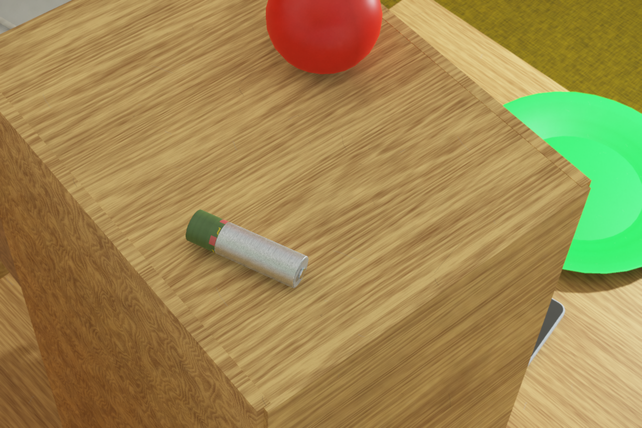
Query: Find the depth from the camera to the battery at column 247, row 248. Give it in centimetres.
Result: about 61.3cm
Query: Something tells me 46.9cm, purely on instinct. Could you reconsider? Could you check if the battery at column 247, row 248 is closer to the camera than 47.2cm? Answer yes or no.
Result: no
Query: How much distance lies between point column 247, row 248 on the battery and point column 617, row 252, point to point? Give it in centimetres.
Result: about 71.3cm
